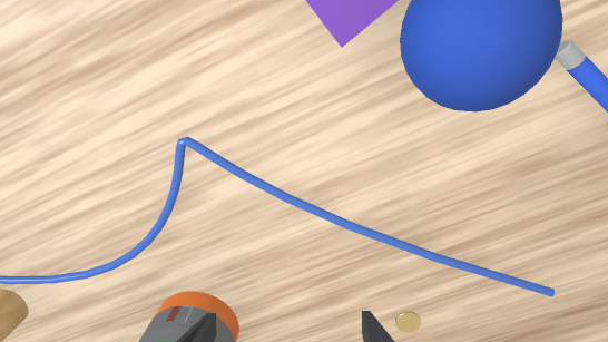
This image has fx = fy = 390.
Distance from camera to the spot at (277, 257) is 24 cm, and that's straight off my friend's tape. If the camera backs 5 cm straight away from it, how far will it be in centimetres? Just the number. 29
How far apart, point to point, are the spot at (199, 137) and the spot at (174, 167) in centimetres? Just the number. 2
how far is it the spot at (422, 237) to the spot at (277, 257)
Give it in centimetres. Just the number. 9
